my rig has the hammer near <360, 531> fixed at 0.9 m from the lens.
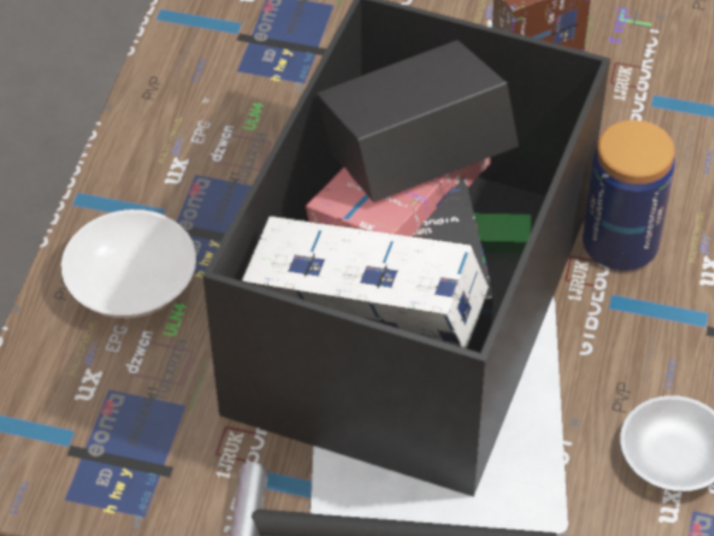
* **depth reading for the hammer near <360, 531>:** 0.9 m.
